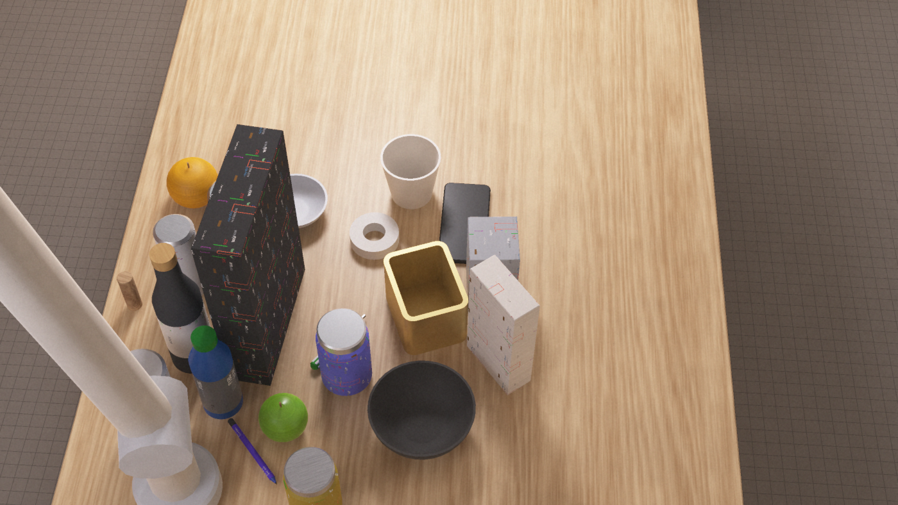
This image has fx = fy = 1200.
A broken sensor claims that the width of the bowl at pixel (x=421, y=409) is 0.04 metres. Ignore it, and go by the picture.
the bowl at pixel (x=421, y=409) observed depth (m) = 1.54
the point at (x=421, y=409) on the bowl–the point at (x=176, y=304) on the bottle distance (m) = 0.34
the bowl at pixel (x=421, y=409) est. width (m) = 0.14
